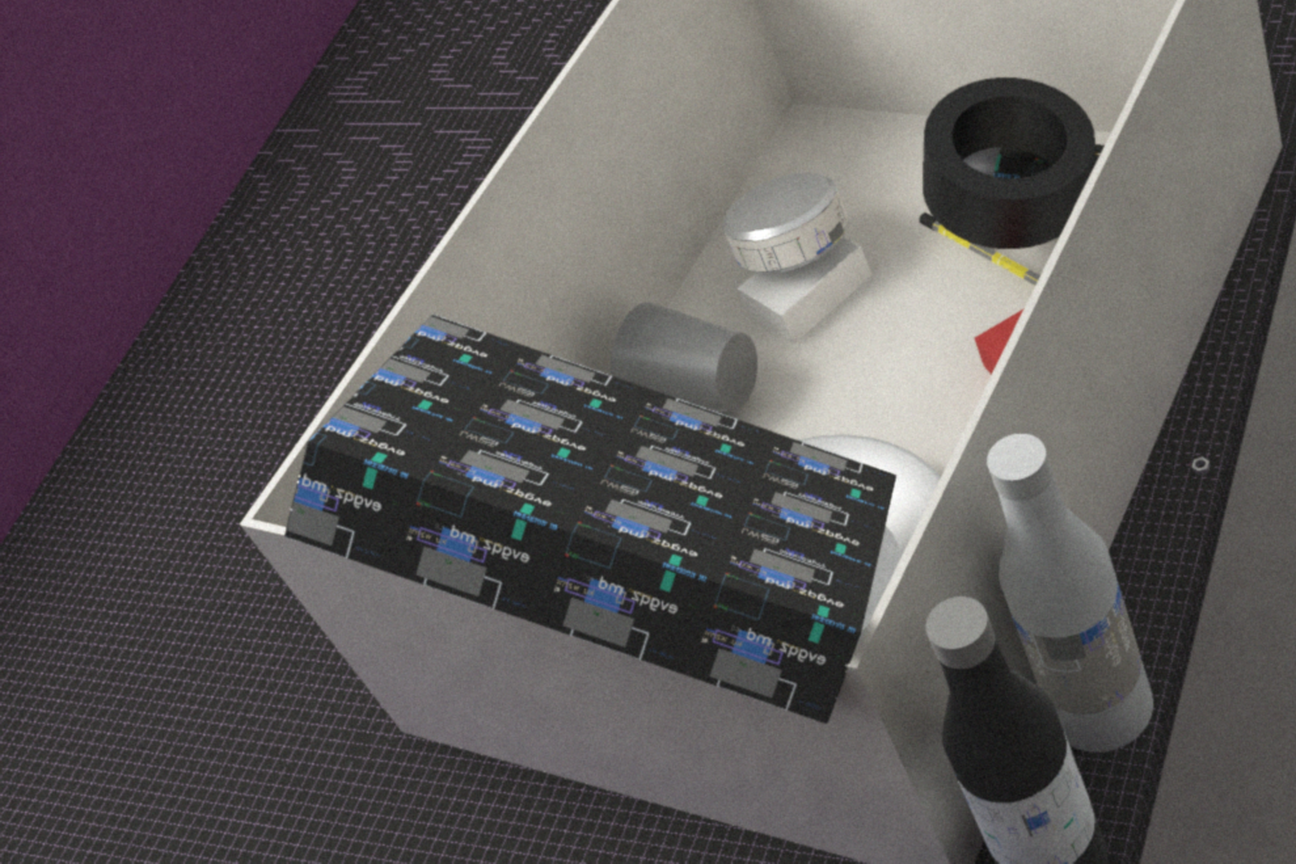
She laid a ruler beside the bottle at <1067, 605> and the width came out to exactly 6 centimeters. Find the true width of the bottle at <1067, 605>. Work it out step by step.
True size = 6.0 cm (from the question)
There's nothing to calculate: the width is 6.0 cm.
